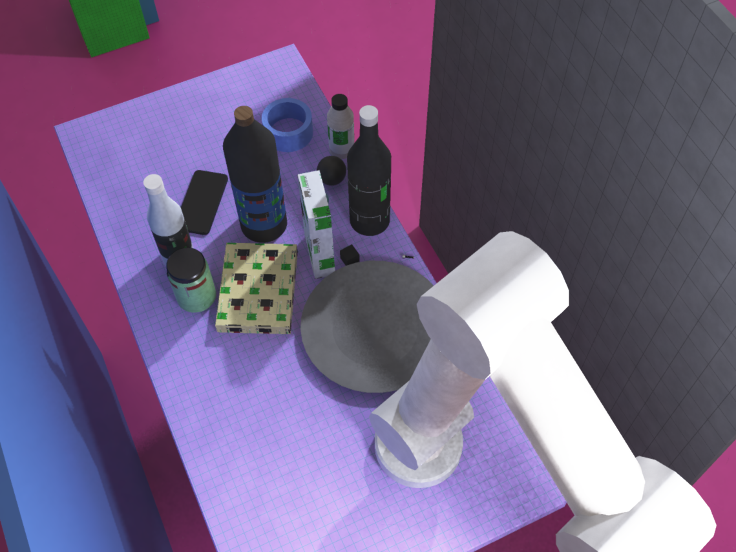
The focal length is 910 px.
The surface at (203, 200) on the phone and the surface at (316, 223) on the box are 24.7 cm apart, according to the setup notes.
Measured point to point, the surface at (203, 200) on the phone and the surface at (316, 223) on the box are 24.7 cm apart.
